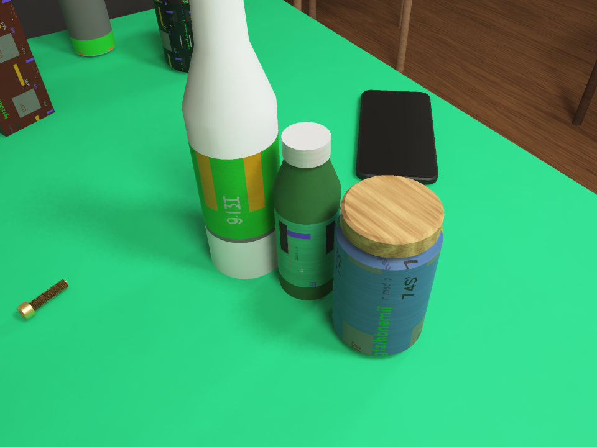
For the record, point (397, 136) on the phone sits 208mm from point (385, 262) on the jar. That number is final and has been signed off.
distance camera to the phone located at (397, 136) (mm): 415
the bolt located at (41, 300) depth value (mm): 305
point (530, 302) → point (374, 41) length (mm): 1518
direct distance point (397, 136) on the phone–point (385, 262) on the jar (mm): 208
